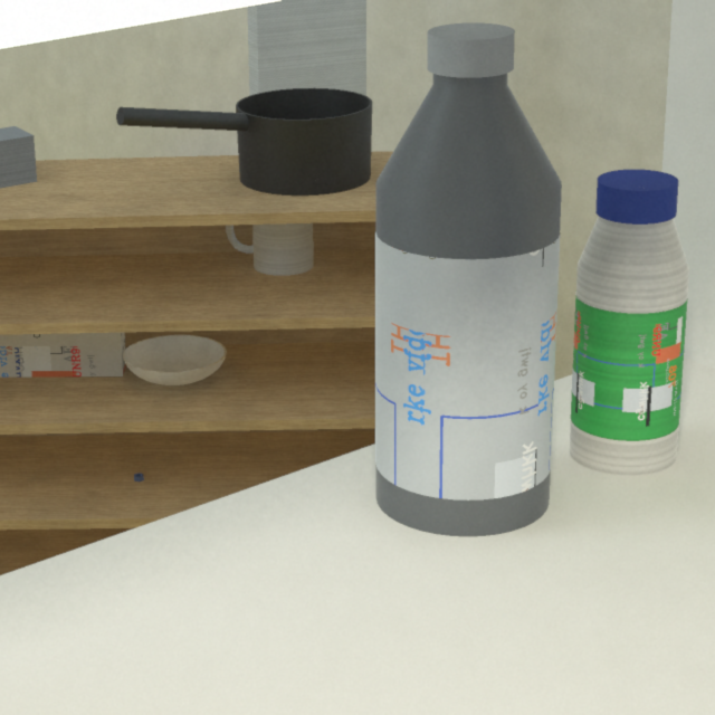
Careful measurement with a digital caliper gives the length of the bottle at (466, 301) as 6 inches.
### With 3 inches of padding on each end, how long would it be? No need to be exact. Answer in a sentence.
That comes to 12 inches.

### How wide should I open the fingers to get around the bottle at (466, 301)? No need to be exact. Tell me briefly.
2 inches wide.

